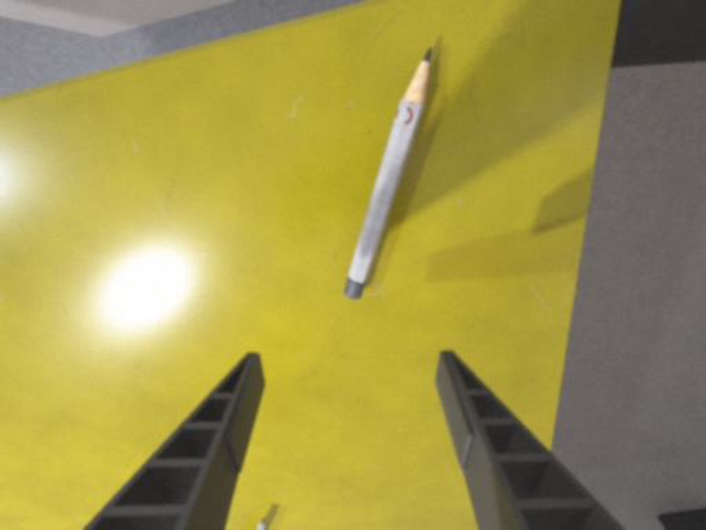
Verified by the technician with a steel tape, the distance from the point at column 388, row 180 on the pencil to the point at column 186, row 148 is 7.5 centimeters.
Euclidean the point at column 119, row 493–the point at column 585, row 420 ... 185.2 centimeters
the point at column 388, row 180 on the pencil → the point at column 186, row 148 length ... 7.5 centimeters
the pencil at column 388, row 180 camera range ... 11.8 centimeters
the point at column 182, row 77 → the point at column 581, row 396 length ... 171.6 centimeters
